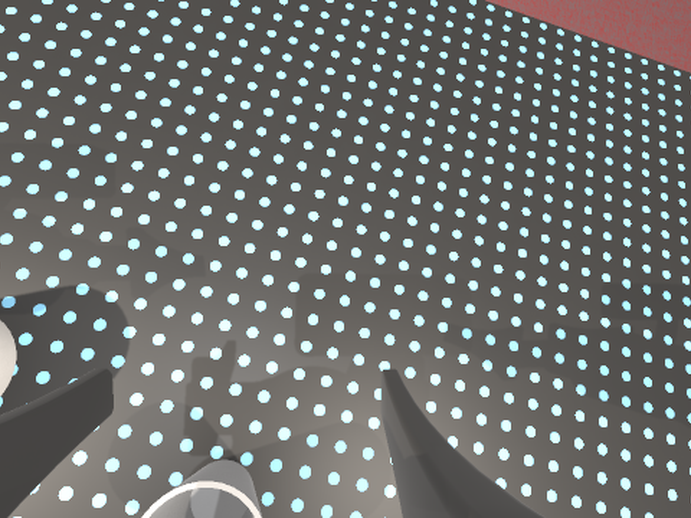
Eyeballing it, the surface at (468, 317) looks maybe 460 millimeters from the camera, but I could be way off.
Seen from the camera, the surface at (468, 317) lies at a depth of 378 millimeters.
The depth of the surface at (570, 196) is 440 millimeters.
